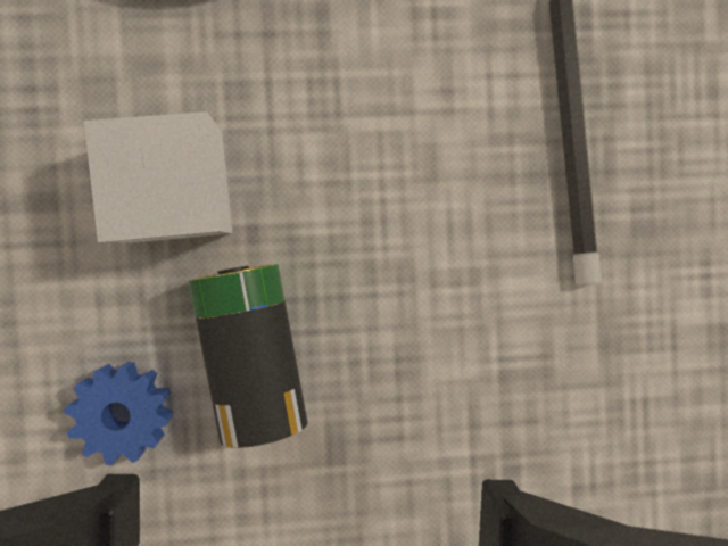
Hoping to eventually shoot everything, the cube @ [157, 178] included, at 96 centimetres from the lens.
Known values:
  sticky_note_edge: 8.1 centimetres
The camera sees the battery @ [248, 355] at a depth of 22.4 centimetres.
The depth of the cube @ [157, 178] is 21.3 centimetres.
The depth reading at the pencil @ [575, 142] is 25.6 centimetres.
